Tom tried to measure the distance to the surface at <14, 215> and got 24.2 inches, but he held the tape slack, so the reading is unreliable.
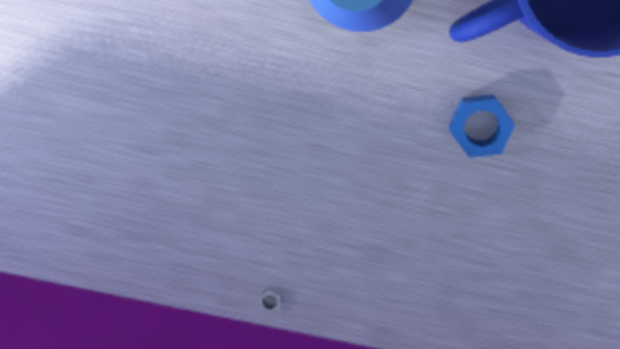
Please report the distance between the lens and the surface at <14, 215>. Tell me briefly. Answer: It's roughly 20.8 inches from the lens.
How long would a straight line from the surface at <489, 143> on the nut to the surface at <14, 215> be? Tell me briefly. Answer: I'd say 11 inches.
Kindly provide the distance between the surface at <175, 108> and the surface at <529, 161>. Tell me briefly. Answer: Roughly 8.2 inches.
